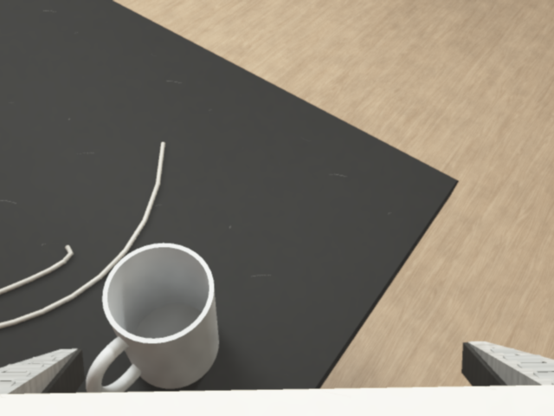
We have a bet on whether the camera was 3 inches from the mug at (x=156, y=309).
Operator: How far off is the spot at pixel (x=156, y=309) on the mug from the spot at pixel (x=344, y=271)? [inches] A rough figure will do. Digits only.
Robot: 7
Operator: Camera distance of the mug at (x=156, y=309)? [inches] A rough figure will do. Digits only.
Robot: 16
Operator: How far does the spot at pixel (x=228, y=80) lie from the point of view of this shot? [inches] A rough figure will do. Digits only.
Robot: 24
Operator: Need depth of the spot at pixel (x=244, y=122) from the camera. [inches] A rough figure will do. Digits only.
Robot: 22
